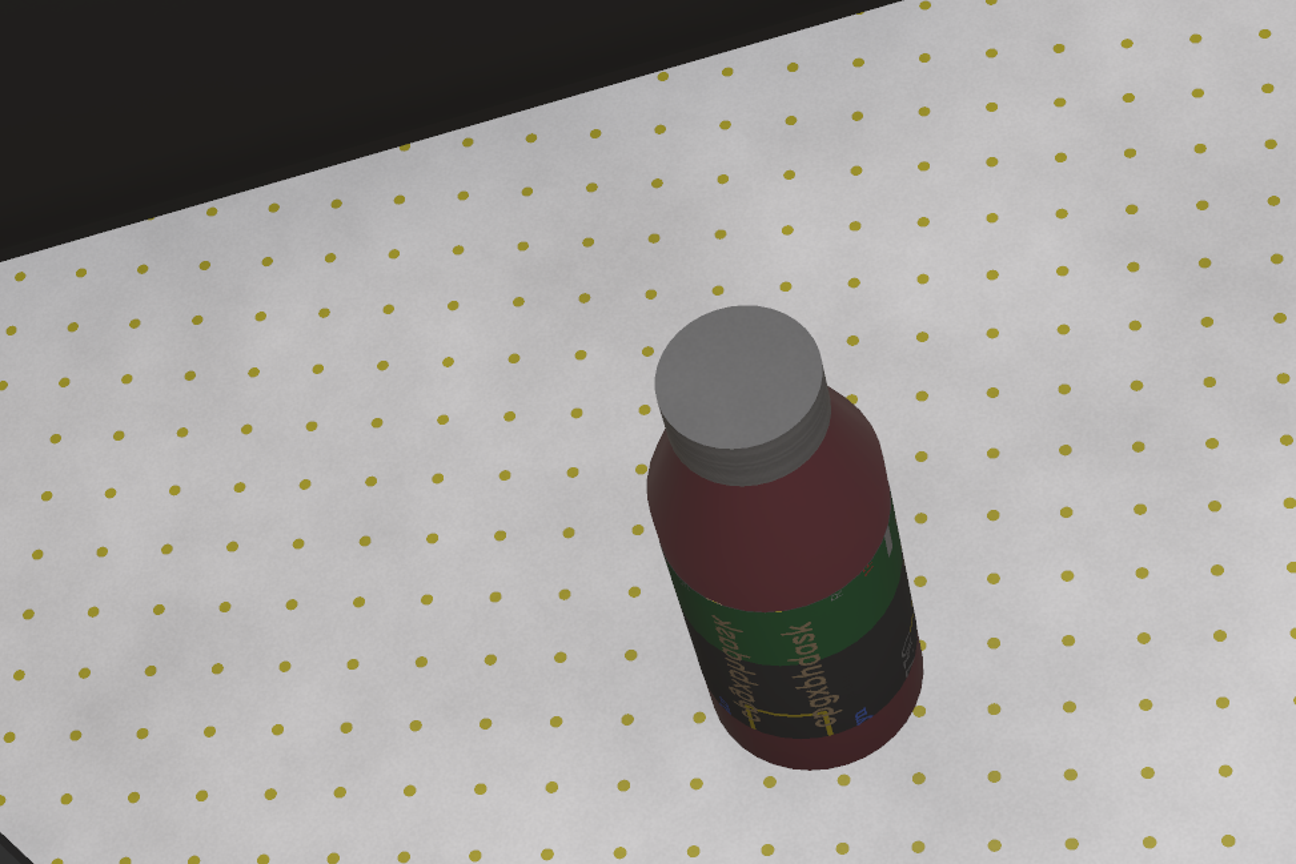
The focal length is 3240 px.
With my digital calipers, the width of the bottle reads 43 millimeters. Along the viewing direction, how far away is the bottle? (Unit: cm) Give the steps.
Physical size ≈ 4.3 cm, as given
Endpoints: (667, 565), (892, 509)
Size in pixels = √((892 - 667)² + (565 - 509)²) = 232 px
Depth = focal length · physical size / size in pixels = 3240 · 4.3 / 232 = 60.1 cm
